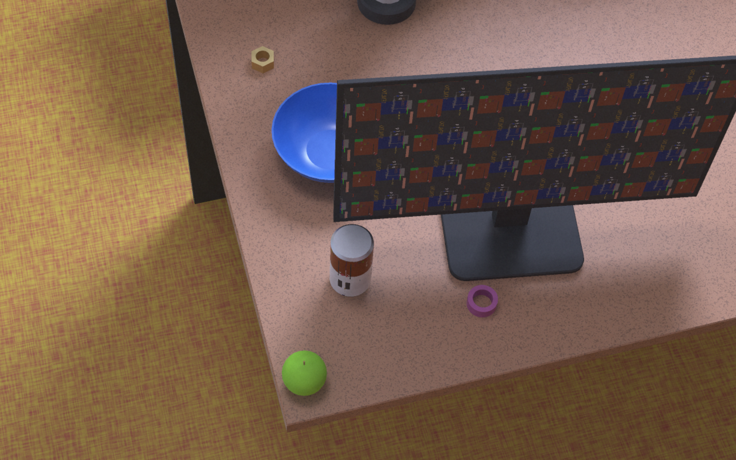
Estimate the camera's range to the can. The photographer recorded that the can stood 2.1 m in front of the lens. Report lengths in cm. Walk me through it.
Distance ~ 210.0 cm (from the question)
No estimate is needed, so the answer is 210.0 cm.
